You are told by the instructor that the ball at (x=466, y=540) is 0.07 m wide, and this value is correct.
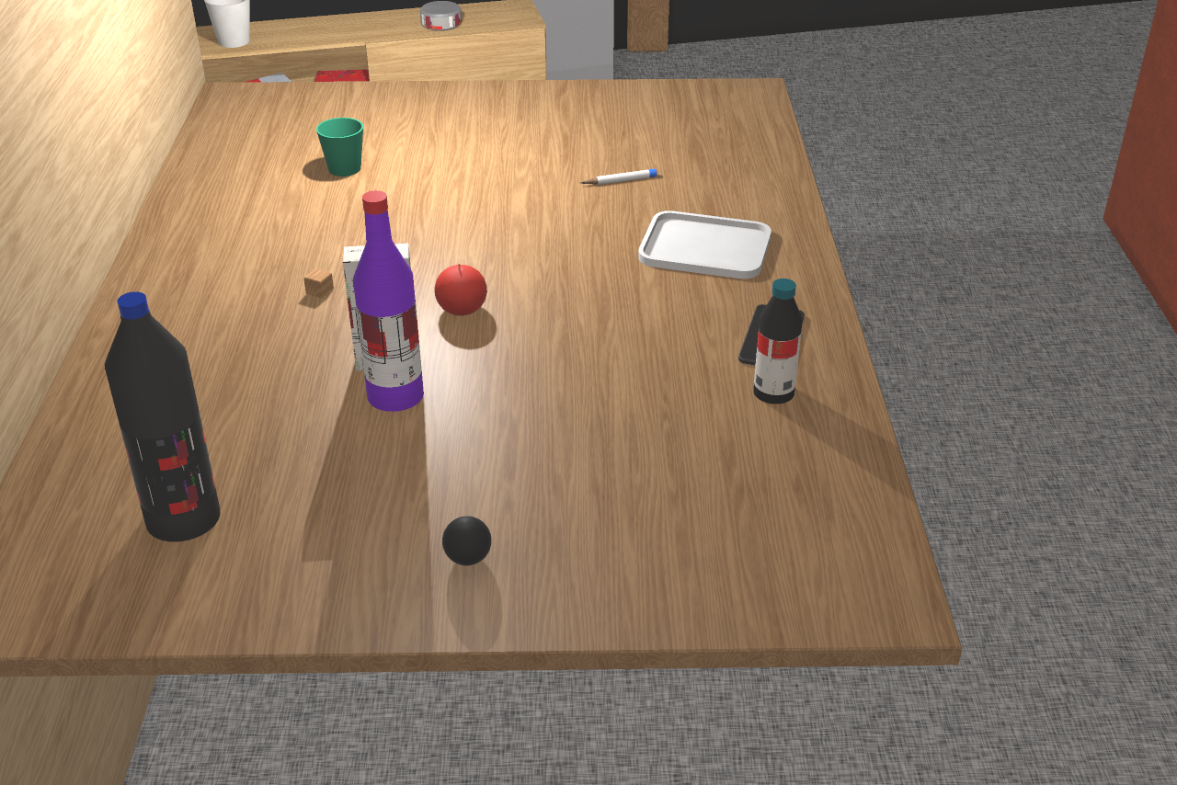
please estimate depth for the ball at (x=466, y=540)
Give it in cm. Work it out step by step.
Actual span = 7.0 cm (as stated)
Edge pixels: (449, 558), (484, 523)
Span in pixels = √((484 - 449)² + (558 - 523)²) = 49 px
Focal length ≈ 1370 px
Depth = focal length · actual span / span in pixels = 1370 · 7.0 / 49 = 195.7 cm
